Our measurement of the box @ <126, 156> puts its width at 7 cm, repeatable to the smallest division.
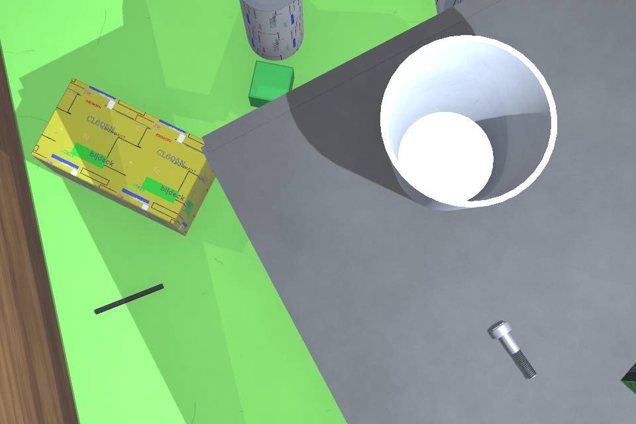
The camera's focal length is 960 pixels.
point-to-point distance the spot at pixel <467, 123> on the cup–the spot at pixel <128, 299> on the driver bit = 35 cm.
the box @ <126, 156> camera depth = 70 cm.
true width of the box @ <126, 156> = 7 cm.
